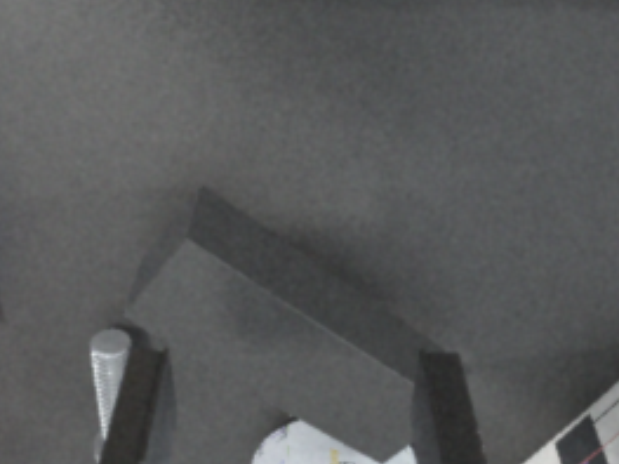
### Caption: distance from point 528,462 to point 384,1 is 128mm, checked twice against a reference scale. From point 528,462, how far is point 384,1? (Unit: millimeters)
128

